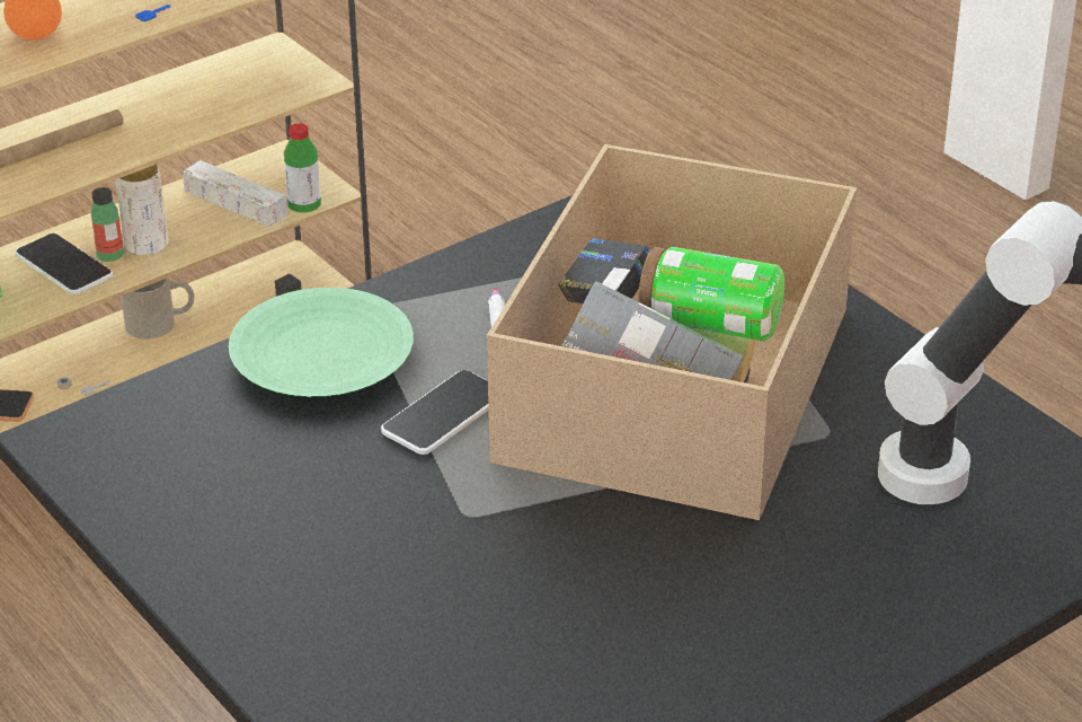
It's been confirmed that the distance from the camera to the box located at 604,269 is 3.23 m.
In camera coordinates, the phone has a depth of 3.27 m.
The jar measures 0.1 m across.
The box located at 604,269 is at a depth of 3.23 m.
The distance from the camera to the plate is 3.42 m.
